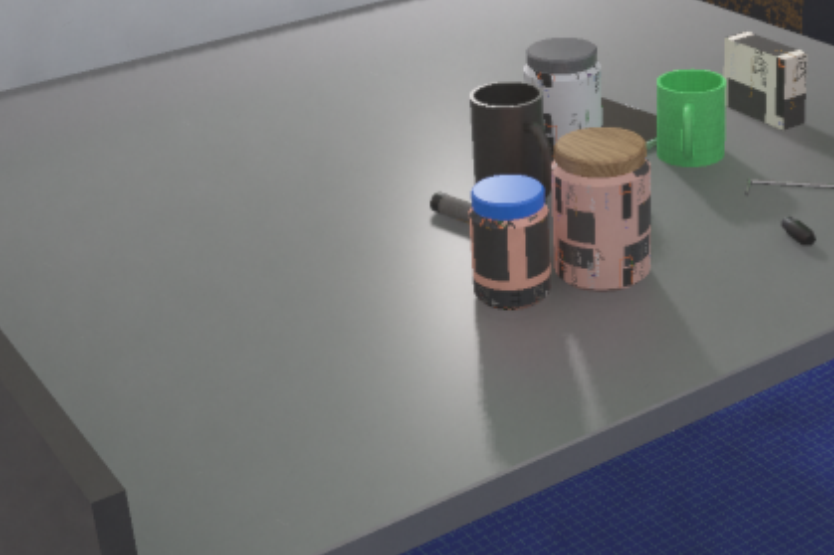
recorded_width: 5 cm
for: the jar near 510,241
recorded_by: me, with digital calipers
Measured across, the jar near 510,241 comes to 5 cm.
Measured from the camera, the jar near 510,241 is 95 cm away.
